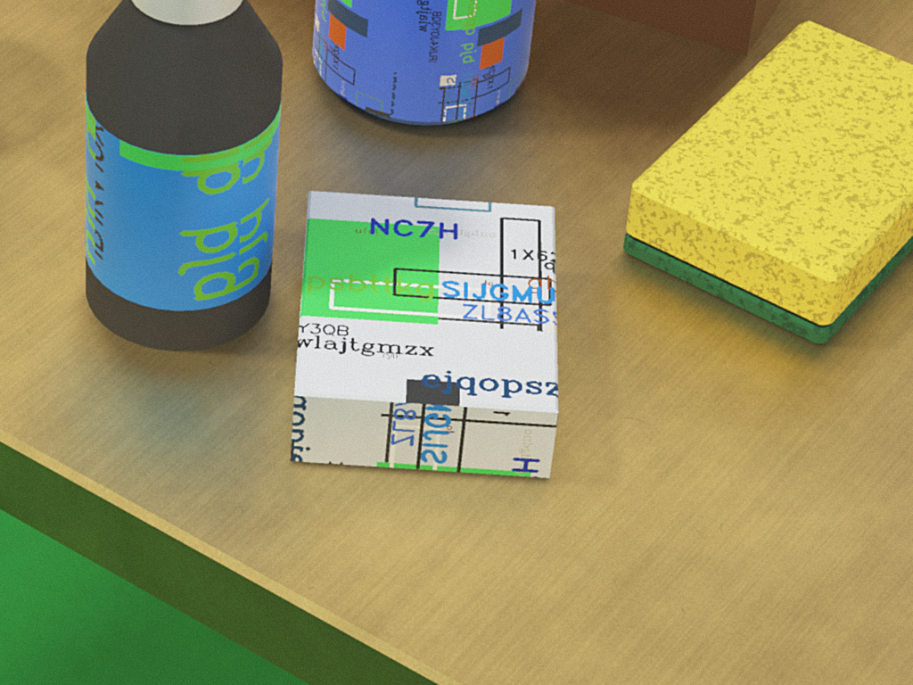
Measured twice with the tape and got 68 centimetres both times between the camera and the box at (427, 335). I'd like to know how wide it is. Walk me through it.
Distance ≈ 68.0 cm (from the question)
Edges: (299, 325), (557, 342)
Size in the image = √((557 - 299)² + (342 - 325)²) = 259 px
Focal length ≈ 3220 px
Actual size = distance × size in the image / focal length = 68.0 × 259 / 3220 = 5.5 cm
